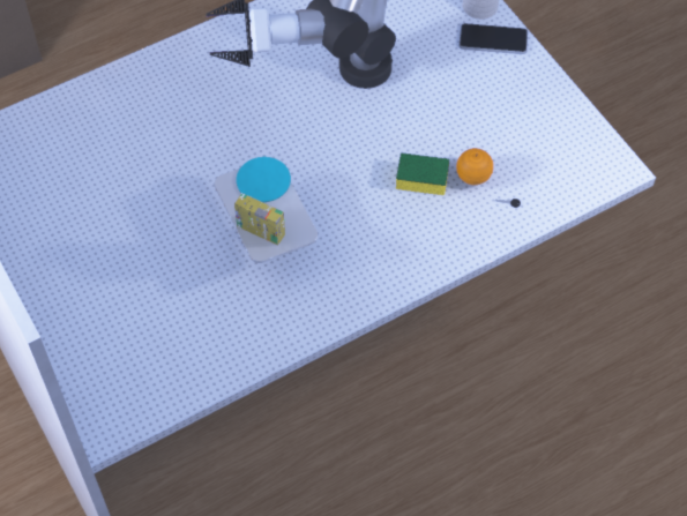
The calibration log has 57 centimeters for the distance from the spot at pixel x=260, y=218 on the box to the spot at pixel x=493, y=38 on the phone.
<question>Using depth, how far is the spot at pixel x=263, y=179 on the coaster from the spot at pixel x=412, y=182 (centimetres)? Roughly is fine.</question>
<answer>23</answer>
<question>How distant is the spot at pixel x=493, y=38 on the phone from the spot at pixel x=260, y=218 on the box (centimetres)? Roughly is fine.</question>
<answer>57</answer>
